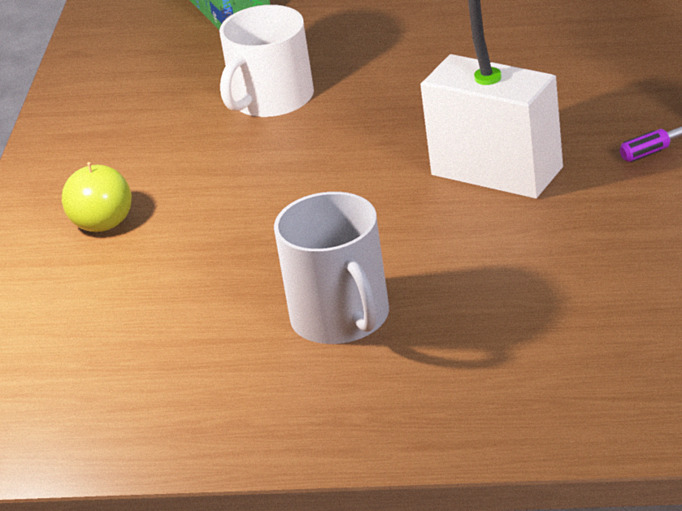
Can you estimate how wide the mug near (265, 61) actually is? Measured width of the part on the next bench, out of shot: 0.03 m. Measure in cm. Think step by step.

Depth ≈ 210.2 cm
Edges: (226, 67), (307, 54)
Apparent span = √((307 - 226)² + (67 - 54)²) = 82 px
Focal length ≈ 2160 px
Real span = depth × apparent span / focal length = 210.2 × 82 / 2160 = 8.0 cm
